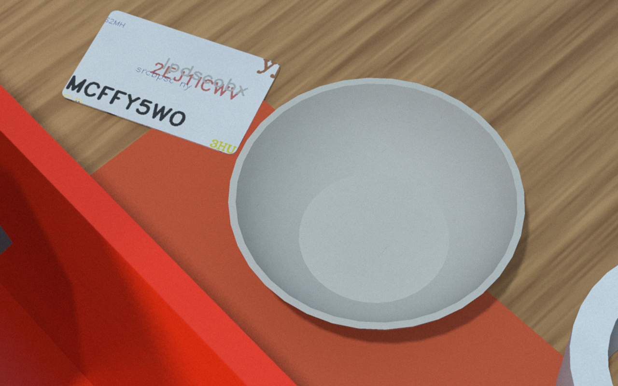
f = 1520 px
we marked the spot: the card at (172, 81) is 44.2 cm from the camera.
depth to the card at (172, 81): 44.2 cm
